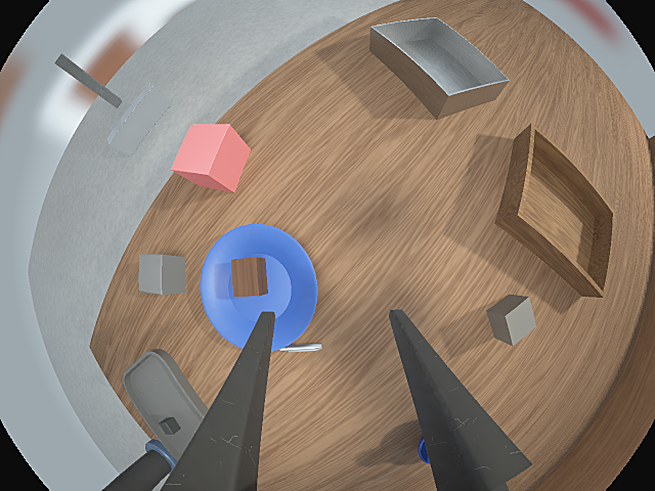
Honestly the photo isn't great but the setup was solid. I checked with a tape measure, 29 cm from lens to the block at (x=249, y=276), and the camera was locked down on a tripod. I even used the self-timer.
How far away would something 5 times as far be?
145 cm
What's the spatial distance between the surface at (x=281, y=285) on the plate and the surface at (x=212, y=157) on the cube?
20.6 cm
